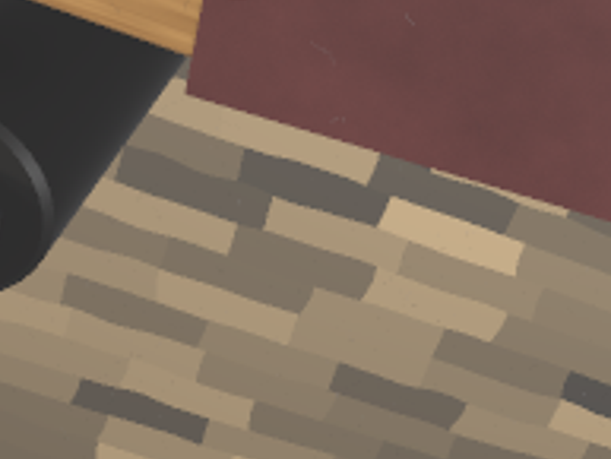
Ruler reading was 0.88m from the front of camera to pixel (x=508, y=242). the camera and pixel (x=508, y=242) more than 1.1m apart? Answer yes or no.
No.
